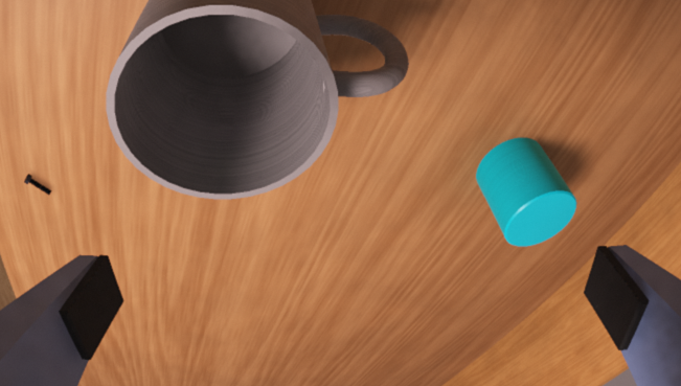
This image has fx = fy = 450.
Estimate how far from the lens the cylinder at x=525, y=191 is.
Approx. 28 centimeters.
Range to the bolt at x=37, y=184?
Approx. 26 centimeters.
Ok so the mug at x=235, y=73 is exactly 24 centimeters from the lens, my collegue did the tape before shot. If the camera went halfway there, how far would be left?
12 centimeters.
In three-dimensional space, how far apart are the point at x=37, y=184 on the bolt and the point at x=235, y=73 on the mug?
Approx. 17 centimeters.
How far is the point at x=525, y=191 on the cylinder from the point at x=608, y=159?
Approx. 14 centimeters.
